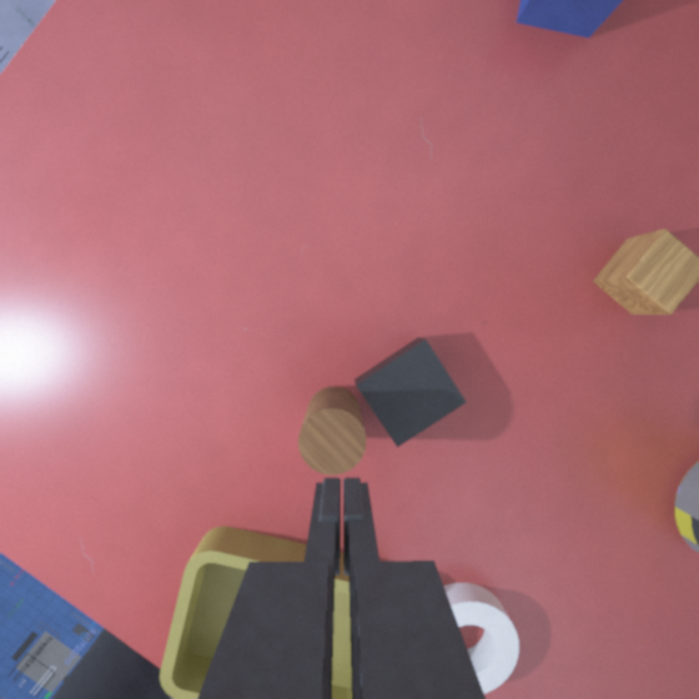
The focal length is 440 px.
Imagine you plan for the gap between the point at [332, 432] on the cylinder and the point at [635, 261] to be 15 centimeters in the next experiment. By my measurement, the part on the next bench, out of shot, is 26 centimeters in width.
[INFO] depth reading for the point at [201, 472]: 27 centimeters
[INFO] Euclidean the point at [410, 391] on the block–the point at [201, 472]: 14 centimeters
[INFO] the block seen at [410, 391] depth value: 25 centimeters
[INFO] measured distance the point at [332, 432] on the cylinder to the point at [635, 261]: 19 centimeters
